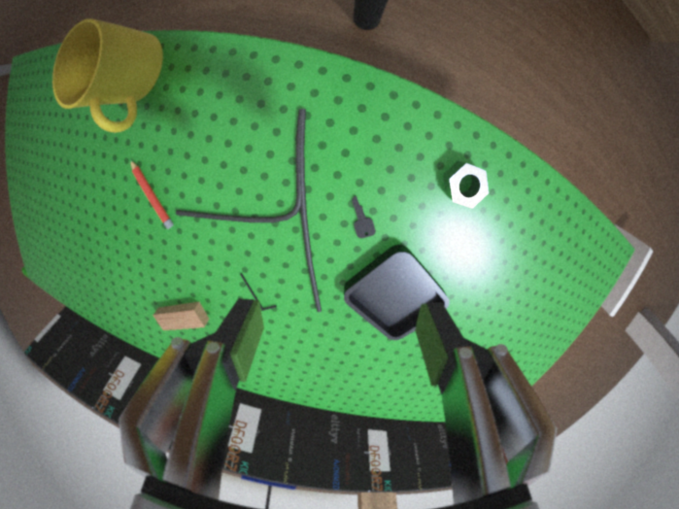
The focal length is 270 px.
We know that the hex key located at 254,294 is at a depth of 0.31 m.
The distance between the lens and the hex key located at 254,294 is 0.31 m.
